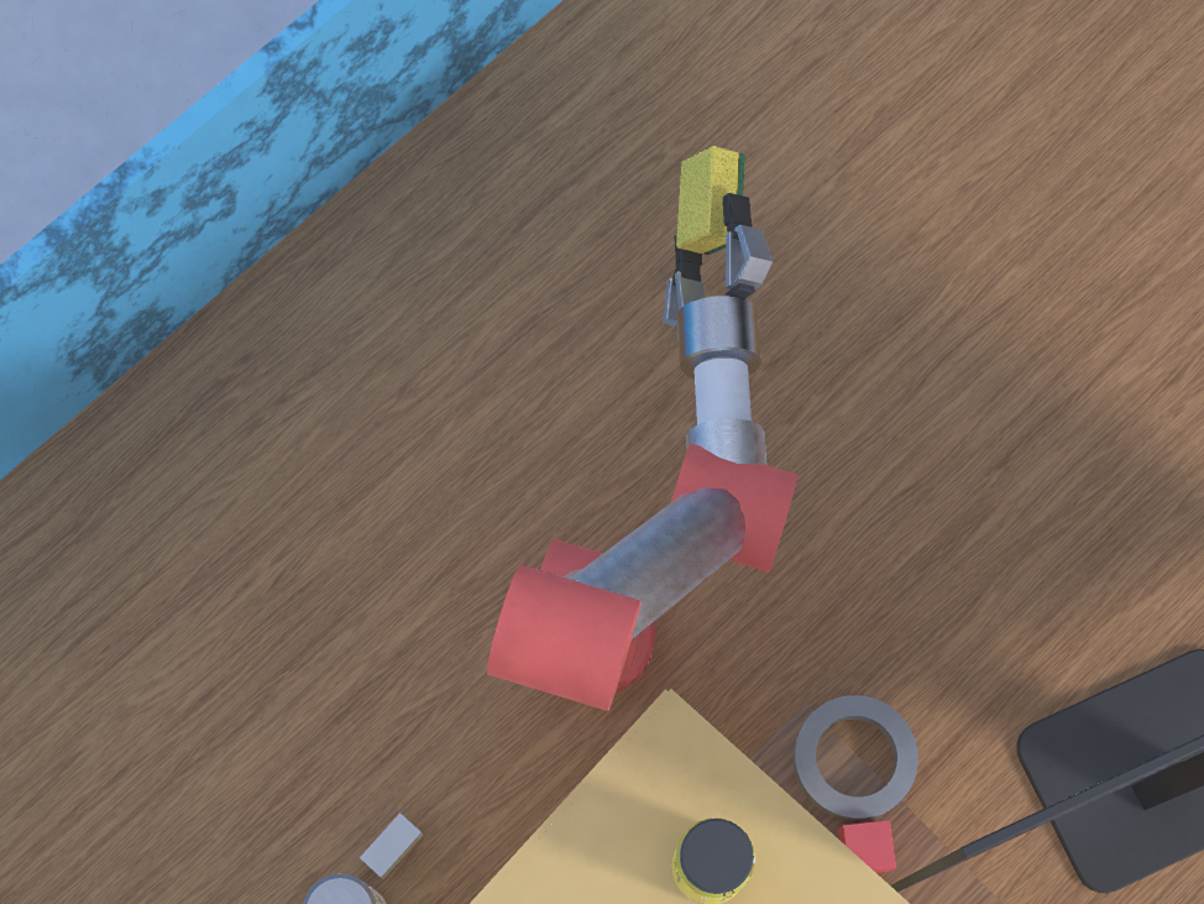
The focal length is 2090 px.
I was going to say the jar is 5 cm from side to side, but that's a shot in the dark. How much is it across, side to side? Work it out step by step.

Distance ≈ 161.2 cm
Endpoints: (682, 891), (743, 830)
Size in pixels = √((743 − 682)² + (891 − 830)²) = 86 px
Actual size = distance × size in pixels / focal length = 161.2 × 86 / 2090 = 6.6 cm
